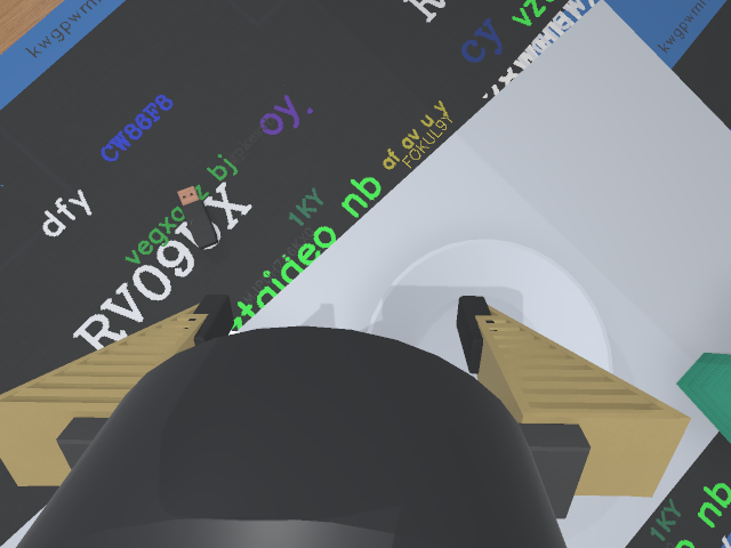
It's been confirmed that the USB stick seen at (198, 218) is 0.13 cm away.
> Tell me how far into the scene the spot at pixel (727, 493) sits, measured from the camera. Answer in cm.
Looks like 33 cm.
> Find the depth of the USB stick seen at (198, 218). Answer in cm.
Roughly 30.7 cm. The 0.13 cm figure must have the wrong number or unit.
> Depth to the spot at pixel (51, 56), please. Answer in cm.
Its depth is about 31.9 cm.
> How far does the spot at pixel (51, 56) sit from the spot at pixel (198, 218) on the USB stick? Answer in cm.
Close to 16.8 cm.
